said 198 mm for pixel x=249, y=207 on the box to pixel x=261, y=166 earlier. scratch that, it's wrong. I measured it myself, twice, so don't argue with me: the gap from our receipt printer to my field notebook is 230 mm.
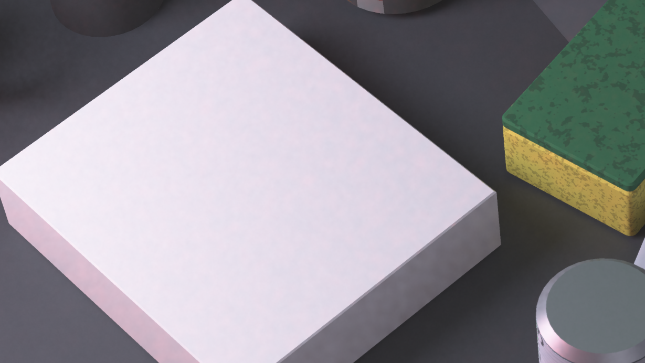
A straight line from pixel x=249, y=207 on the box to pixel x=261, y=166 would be 25 mm long.
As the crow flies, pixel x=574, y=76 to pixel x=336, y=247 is 146 mm.
